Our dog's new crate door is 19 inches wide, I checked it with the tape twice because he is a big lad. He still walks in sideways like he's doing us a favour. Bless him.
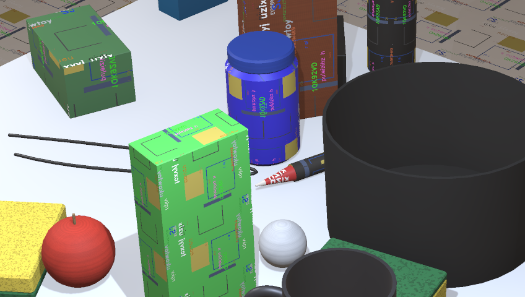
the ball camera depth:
47 inches
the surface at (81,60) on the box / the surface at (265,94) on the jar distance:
9 inches
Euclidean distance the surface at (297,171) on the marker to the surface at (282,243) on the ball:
6 inches
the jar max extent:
5 inches
